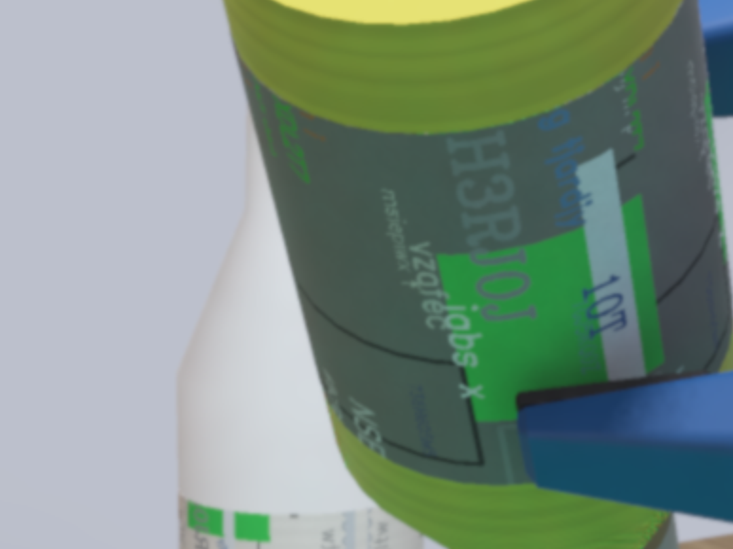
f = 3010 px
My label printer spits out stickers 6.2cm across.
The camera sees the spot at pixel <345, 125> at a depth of 31.5cm.
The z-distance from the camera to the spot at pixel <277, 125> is 32.5cm.
